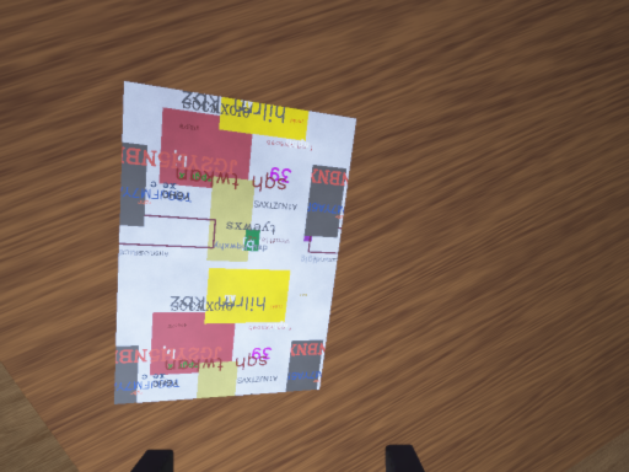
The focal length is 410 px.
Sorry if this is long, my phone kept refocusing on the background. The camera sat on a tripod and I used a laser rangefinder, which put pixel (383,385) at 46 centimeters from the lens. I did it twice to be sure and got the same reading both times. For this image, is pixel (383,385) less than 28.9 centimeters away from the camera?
no
